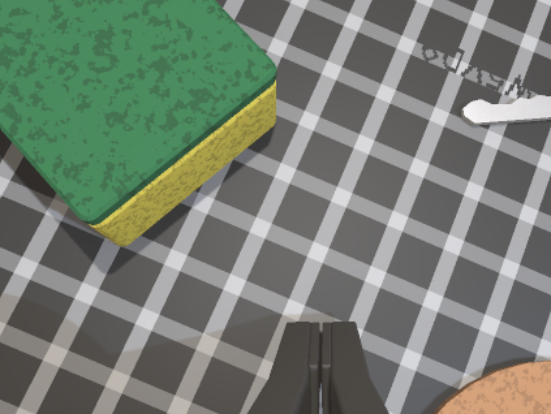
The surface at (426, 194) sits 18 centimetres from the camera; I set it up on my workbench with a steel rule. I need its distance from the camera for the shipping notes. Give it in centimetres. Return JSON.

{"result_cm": 18}

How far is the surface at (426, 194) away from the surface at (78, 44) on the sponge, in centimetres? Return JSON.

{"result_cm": 10.7}

